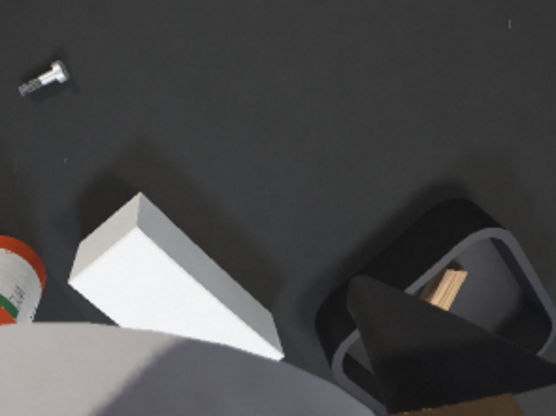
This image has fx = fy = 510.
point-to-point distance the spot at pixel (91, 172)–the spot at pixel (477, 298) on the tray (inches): 11
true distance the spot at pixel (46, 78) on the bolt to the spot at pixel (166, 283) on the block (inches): 5
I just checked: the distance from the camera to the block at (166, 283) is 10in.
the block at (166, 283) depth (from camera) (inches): 10
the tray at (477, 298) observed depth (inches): 14
